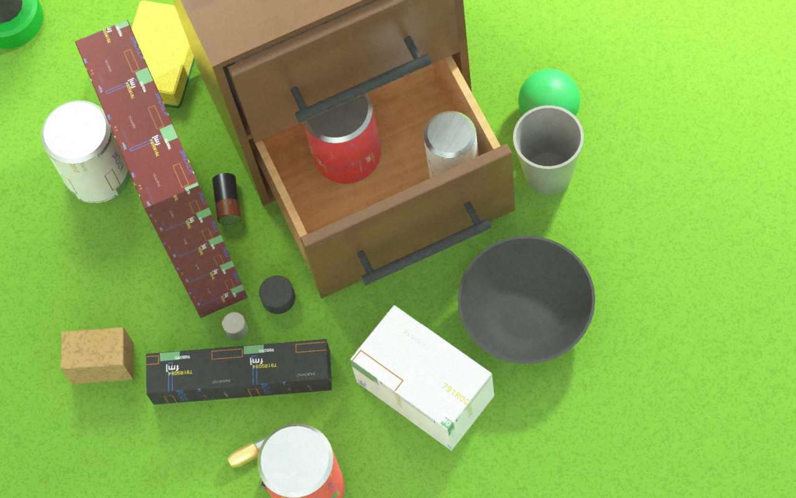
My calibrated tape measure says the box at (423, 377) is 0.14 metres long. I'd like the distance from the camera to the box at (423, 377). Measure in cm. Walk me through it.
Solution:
Real size ≈ 14.0 cm (as stated)
Edge pixels: (368, 337), (478, 416)
Size in pixels = √((478 - 368)² + (416 - 337)²) = 135 px
Focal length ≈ 1840 px
Distance = focal length · real size / size in pixels = 1840 · 14.0 / 135 = 190.8 cm
